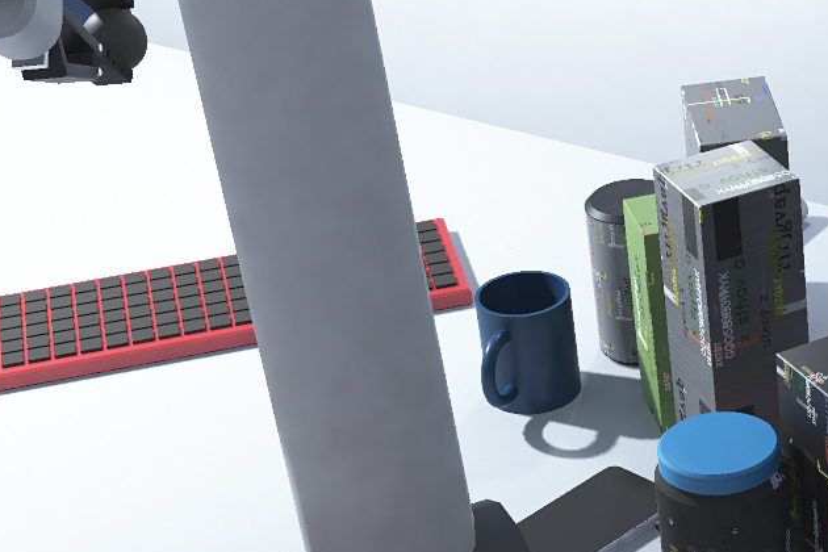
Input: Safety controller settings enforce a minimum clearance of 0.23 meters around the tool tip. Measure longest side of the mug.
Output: 0.1 meters
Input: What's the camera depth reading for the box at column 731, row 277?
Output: 1.56 meters
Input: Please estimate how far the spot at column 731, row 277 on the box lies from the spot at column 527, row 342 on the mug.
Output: 0.22 meters
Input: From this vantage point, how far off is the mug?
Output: 1.72 meters
